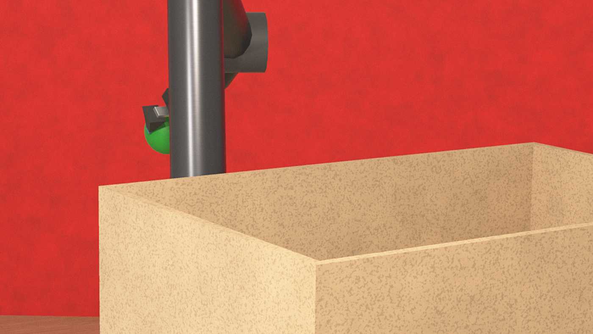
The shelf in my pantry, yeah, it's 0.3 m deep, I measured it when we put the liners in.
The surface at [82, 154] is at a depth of 4.7 m.
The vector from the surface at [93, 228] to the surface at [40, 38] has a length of 0.6 m.
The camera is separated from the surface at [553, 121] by 4.7 m.
